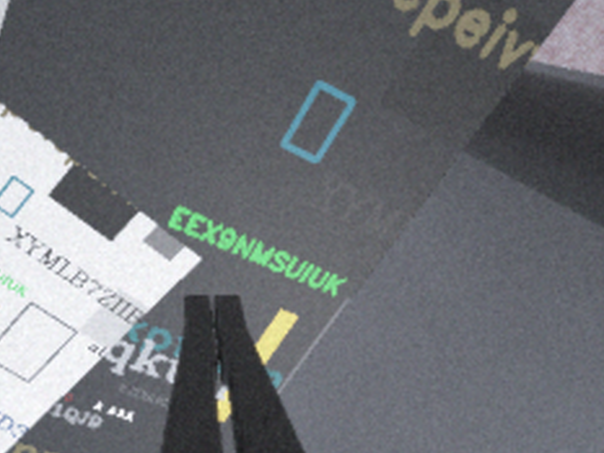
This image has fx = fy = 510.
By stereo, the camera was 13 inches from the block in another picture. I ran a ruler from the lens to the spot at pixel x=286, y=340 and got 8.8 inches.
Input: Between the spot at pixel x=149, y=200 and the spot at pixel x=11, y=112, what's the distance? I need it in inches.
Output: 2.2 inches.
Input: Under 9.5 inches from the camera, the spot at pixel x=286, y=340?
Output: Yes.
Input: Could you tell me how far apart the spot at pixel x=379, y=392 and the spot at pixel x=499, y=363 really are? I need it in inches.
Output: 5.3 inches.
